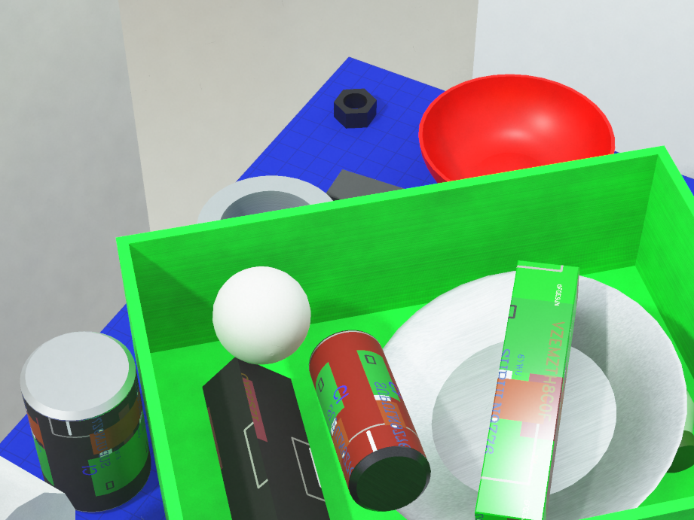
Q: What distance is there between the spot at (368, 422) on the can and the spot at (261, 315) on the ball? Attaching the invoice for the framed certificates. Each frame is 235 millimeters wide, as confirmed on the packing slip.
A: 104 millimeters
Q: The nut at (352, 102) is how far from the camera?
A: 1288 millimeters
